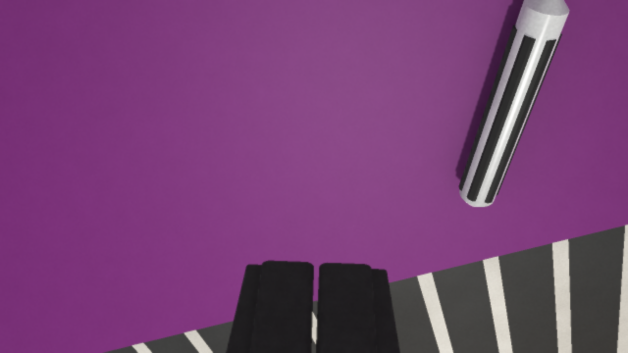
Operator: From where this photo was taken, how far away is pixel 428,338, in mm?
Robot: It's roughly 264 mm from the lens.
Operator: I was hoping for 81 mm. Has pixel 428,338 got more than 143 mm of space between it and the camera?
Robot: Yes
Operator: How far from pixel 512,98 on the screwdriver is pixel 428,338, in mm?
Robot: I get 139 mm.
